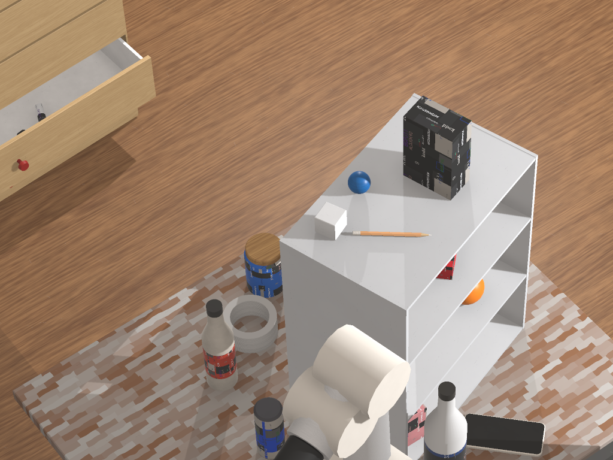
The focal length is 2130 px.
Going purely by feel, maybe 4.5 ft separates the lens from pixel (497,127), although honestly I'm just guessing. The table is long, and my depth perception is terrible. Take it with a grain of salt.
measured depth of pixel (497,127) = 18.3 ft.
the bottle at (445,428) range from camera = 12.2 ft.
